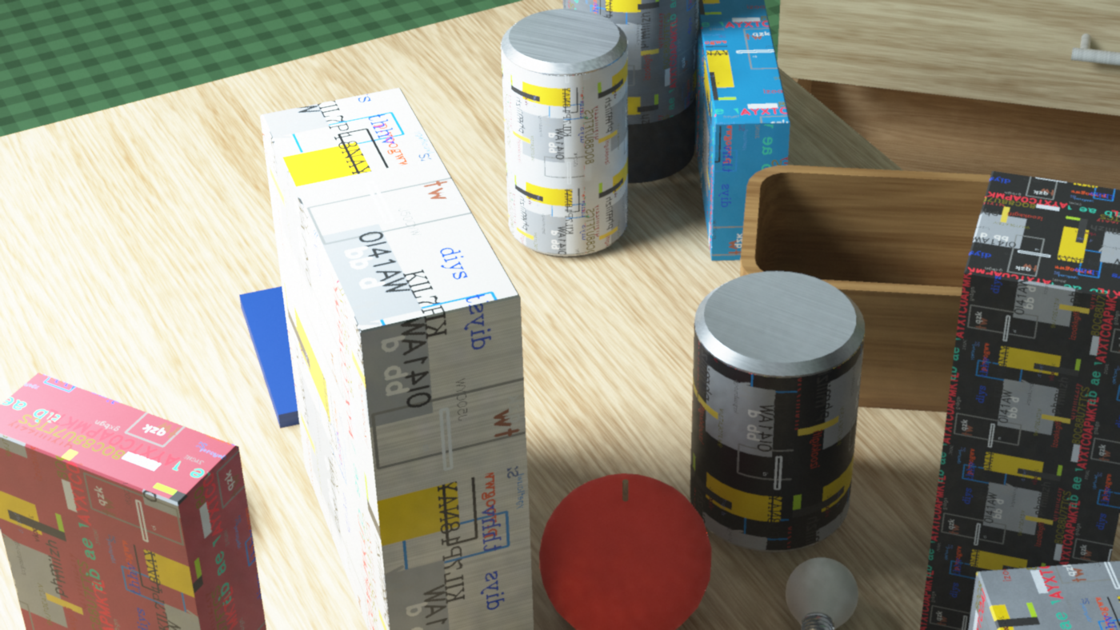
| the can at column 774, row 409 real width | 0.073 m |
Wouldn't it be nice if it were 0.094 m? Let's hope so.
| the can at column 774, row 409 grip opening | 0.073 m |
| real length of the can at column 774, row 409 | 0.126 m |
